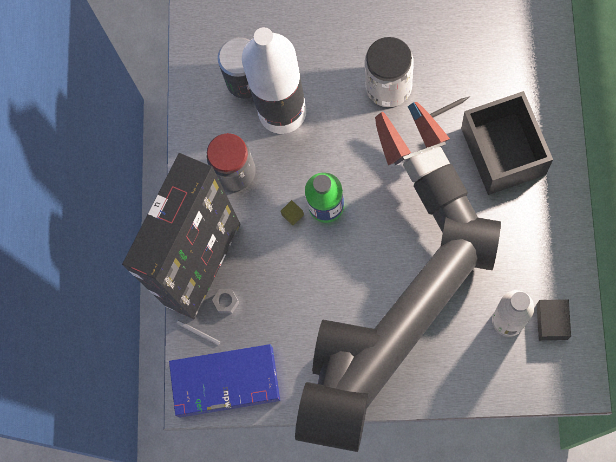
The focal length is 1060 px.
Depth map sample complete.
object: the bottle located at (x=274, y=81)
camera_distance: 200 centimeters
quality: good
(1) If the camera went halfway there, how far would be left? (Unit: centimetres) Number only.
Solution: 100
